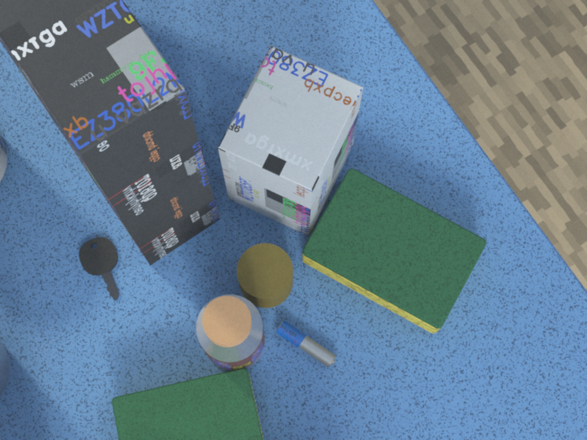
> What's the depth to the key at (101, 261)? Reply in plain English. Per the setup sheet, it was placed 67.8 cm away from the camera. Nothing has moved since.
The distance between the lens and the key at (101, 261) is 67.8 cm.
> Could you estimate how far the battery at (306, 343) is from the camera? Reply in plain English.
Measured from the camera, the battery at (306, 343) is 66.1 cm away.
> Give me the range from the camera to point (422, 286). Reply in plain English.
Seen from the camera, point (422, 286) lies at a depth of 65.1 cm.
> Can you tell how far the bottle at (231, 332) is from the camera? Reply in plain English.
The z-distance from the camera to the bottle at (231, 332) is 58.3 cm.
